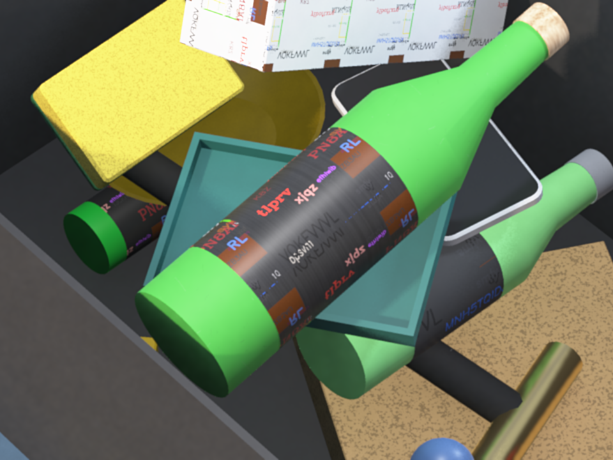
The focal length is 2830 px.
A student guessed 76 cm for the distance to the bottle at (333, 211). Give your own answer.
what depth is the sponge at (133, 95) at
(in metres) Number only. 1.69
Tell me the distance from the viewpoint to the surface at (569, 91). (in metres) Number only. 1.81
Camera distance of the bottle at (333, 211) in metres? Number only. 1.57
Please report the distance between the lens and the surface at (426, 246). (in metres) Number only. 1.65
